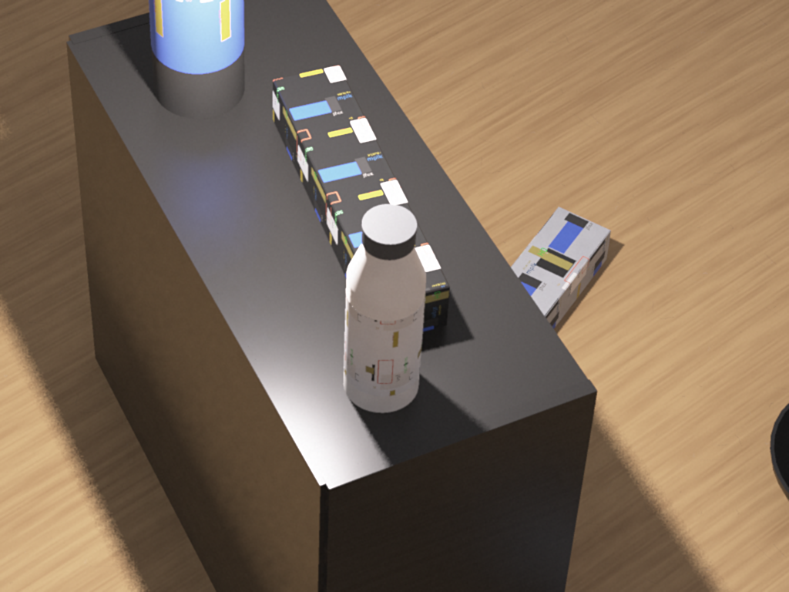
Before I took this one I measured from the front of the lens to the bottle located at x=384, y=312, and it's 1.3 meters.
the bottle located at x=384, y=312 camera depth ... 1.3 meters
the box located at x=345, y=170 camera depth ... 1.4 meters
